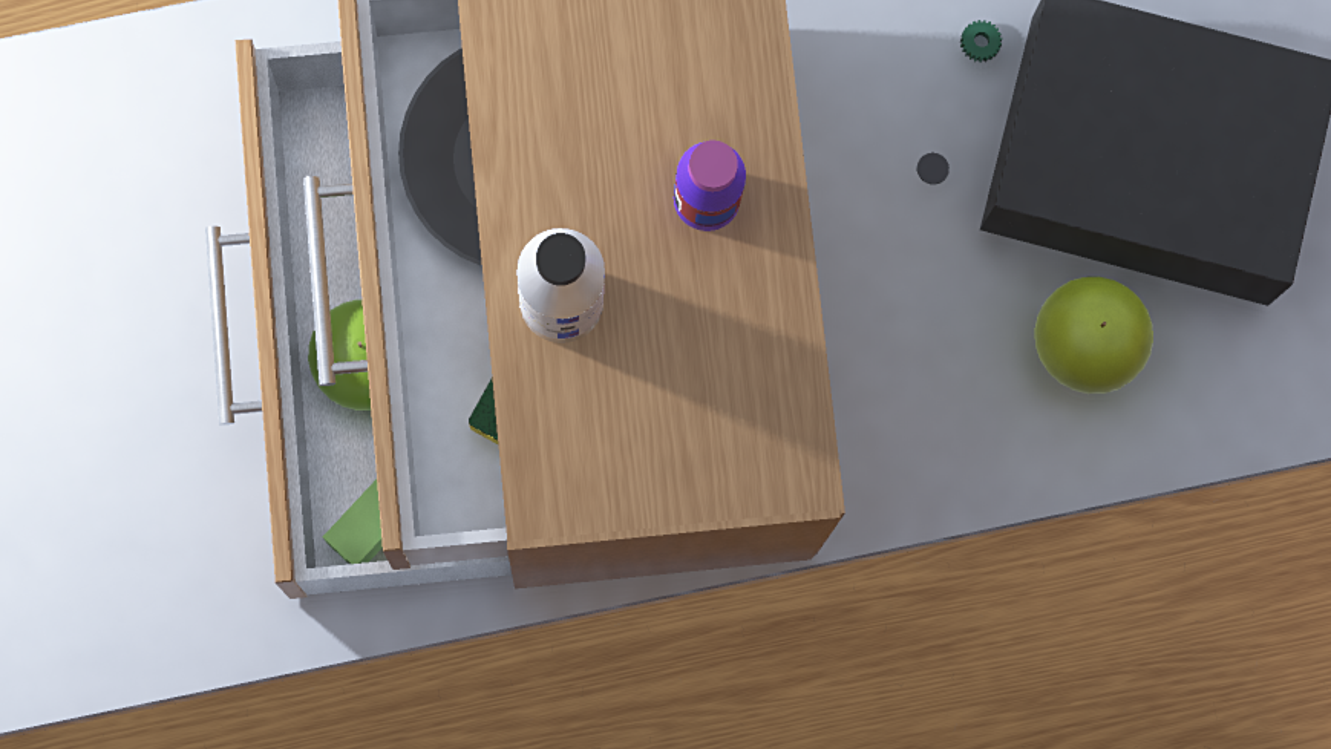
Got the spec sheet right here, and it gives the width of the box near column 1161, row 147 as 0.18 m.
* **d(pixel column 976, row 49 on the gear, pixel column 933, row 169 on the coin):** 0.08 m
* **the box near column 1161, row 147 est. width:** 0.18 m
